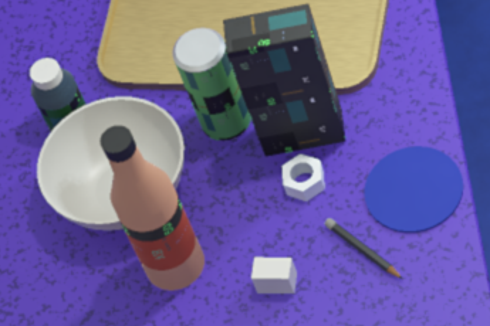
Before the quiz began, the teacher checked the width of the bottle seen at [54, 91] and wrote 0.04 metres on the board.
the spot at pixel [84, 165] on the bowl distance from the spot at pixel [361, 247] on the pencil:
0.28 metres
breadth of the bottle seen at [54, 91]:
0.04 metres
